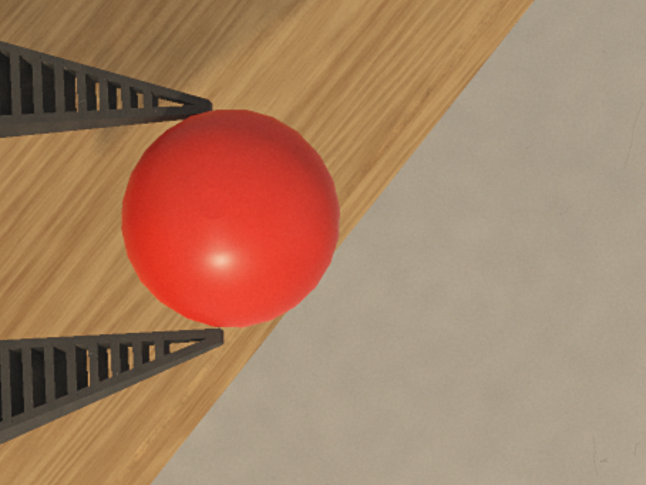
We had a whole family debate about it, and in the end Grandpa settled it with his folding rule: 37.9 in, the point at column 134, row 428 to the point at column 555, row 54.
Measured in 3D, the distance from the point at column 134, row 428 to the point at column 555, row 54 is 37.9 in.
